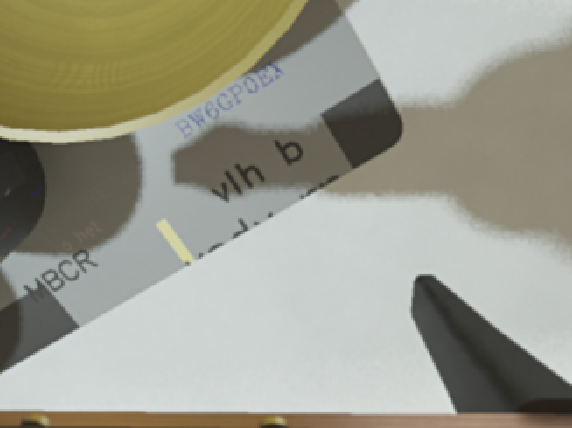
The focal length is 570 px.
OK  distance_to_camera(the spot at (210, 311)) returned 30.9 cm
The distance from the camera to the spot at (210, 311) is 30.9 cm.
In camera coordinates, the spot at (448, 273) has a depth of 30.6 cm.
